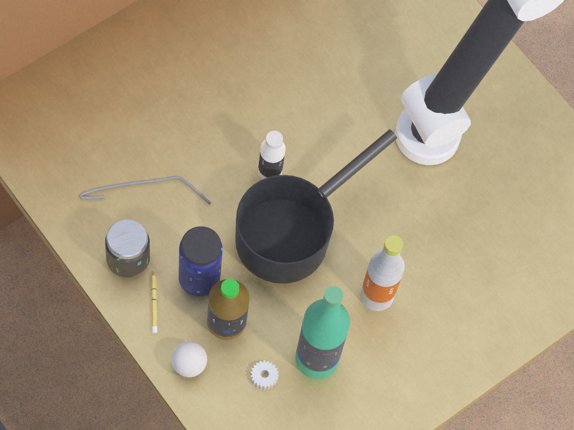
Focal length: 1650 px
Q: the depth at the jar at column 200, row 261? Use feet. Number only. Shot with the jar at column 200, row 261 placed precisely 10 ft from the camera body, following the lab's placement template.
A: 10
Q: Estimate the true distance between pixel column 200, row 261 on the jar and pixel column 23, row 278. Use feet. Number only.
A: 3.2
